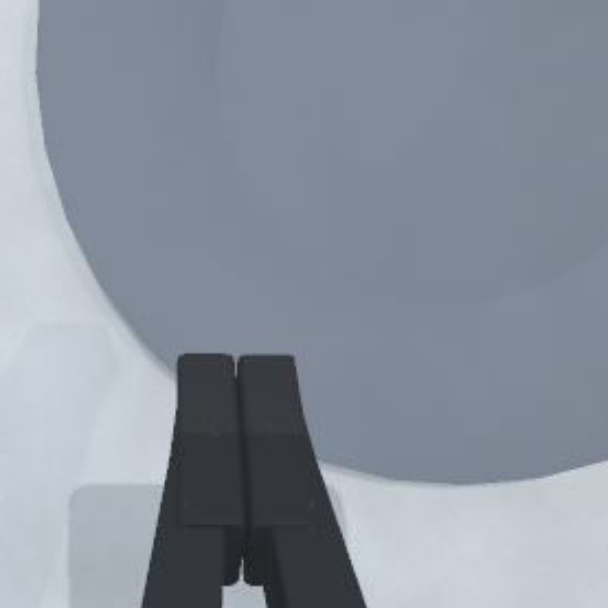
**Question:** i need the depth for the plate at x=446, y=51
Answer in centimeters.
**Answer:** 22.2 cm.

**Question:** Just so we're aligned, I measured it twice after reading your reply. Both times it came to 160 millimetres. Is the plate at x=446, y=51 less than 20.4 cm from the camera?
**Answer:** Yes.

